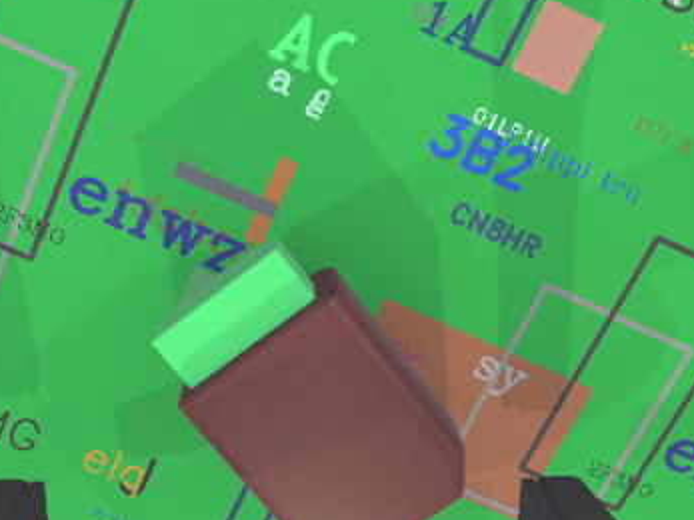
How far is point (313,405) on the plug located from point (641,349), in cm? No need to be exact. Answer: 5 cm.
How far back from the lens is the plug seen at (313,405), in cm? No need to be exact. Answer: 12 cm.
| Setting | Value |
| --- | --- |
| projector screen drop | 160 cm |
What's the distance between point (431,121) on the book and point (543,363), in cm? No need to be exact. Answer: 4 cm.
